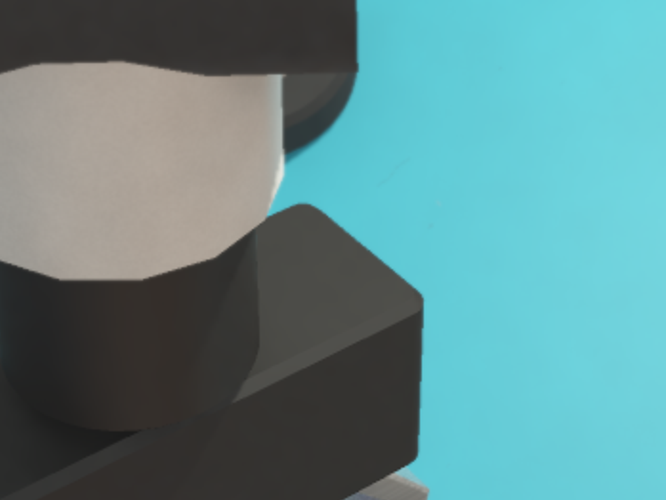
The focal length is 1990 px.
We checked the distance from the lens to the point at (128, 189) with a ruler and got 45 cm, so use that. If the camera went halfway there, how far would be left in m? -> 0.225 metres
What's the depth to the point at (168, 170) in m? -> ~0.451 metres
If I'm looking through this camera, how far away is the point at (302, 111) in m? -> ~1.254 metres
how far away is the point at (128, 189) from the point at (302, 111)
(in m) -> ~0.808 metres
